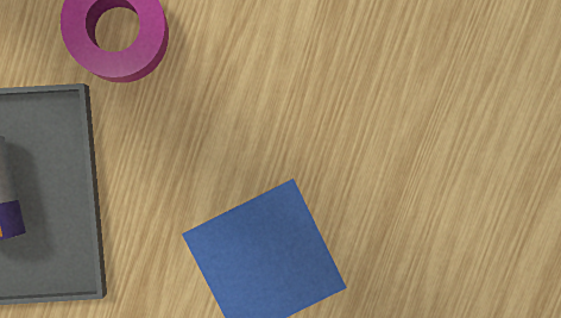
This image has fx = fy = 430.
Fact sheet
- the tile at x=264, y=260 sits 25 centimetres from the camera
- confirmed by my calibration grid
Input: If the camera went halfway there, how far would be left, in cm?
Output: 12.5 centimetres.
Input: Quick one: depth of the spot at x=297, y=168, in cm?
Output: 25.5 centimetres.
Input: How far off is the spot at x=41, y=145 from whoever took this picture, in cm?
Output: 23.3 centimetres.
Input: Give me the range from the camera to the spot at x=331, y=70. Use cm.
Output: 25.7 centimetres.
